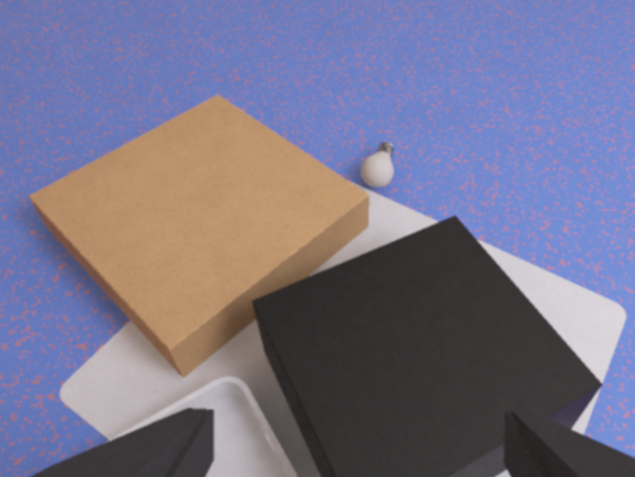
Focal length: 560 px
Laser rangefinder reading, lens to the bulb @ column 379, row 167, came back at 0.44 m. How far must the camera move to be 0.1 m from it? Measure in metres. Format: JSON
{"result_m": 0.34}
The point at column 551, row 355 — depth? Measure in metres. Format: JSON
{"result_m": 0.29}
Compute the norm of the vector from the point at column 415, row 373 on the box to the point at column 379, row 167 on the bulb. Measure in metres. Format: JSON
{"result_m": 0.196}
